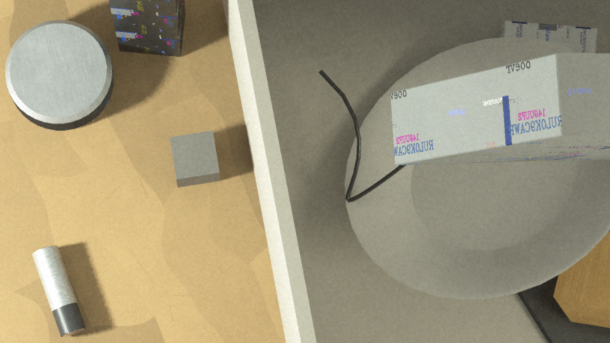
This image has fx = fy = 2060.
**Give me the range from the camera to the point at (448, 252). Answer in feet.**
About 5.2 ft from the camera.

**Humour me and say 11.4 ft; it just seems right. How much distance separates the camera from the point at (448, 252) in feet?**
Its depth is about 5.2 ft.

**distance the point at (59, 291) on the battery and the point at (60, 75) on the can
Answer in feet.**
Roughly 0.6 ft in a straight line.

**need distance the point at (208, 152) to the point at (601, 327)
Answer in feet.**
About 1.1 ft, straight-line.

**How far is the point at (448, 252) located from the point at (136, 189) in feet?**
About 0.8 ft.

